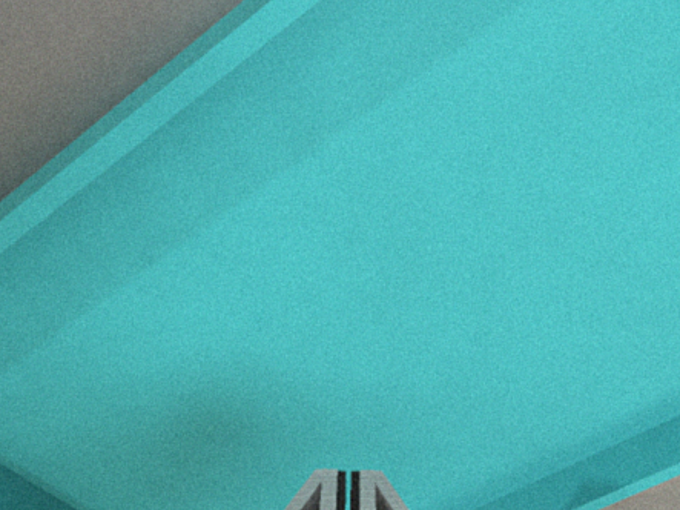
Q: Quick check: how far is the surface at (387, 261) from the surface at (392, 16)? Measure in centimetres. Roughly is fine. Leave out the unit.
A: 6
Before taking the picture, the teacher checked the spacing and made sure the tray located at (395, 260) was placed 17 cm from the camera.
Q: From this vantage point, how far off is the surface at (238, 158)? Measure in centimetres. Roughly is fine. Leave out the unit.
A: 15
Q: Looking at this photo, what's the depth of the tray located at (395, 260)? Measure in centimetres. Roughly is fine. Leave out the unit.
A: 17
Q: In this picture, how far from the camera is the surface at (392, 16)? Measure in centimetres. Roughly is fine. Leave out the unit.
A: 14
